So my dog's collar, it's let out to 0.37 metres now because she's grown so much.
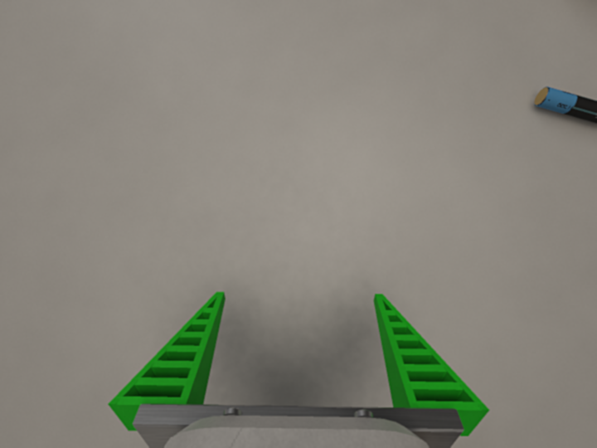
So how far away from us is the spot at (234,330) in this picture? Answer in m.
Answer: 0.174 m
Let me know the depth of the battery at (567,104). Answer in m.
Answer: 0.168 m
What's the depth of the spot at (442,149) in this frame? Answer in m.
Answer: 0.177 m
